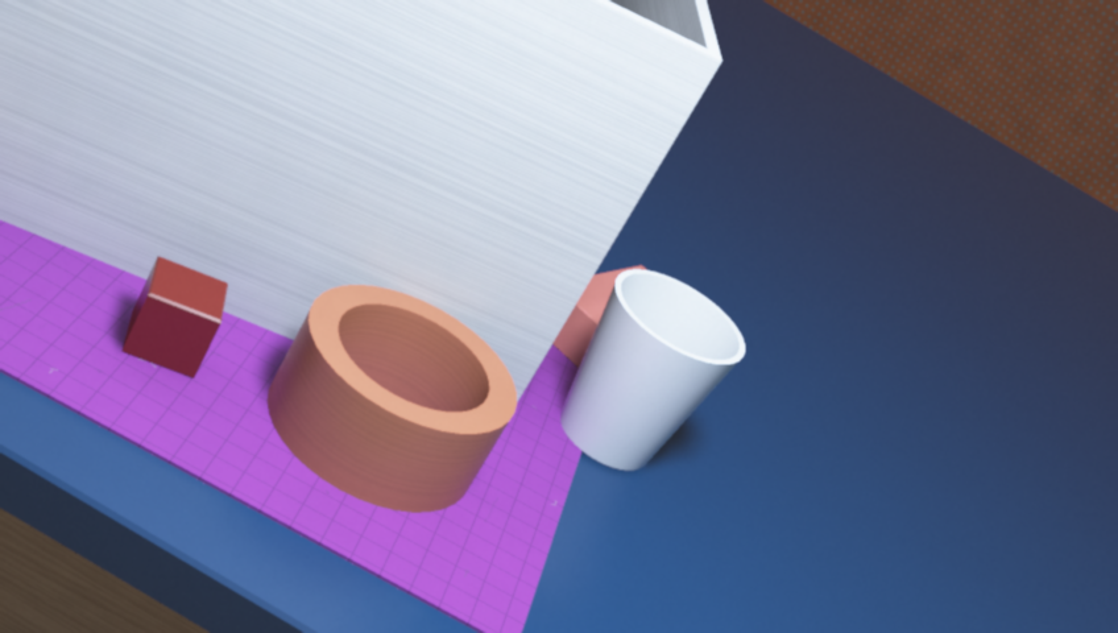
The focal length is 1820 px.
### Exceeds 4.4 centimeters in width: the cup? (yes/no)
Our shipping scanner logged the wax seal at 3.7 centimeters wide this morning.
yes

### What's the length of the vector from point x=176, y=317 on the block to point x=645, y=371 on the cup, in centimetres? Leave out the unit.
23.3

